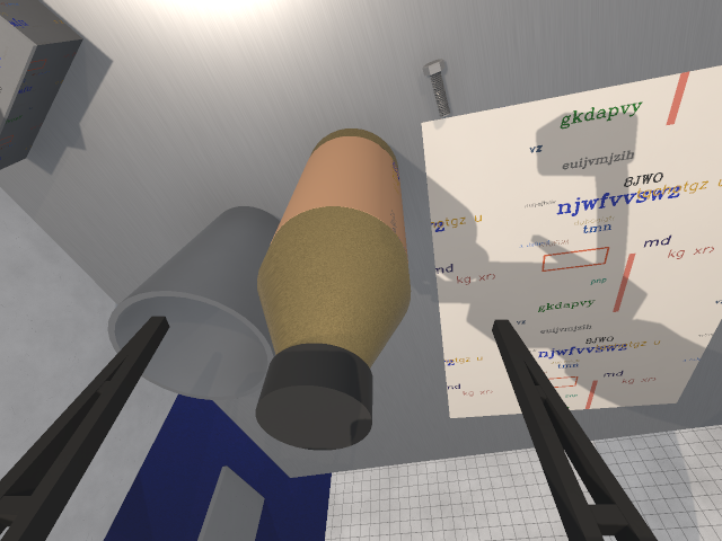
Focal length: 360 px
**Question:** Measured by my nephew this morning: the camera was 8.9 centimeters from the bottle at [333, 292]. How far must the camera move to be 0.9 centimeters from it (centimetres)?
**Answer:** It works out to 8 centimeters.

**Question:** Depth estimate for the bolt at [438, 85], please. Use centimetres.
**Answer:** It's 15.5 centimeters away.

